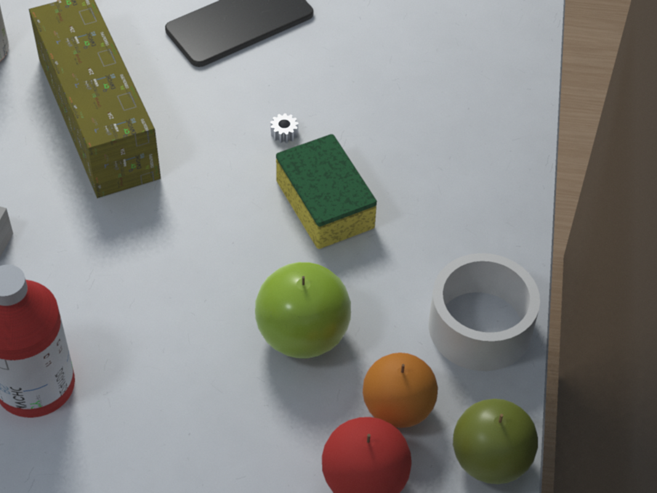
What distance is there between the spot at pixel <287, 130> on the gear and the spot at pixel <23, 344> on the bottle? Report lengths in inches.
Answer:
15.2
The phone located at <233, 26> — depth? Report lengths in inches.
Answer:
56.5
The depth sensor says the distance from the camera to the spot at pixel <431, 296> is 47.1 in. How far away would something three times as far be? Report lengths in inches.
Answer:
141.3
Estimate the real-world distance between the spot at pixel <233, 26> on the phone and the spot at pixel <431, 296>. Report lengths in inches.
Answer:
16.3
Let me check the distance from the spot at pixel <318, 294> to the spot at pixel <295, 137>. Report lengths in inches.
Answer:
10.1
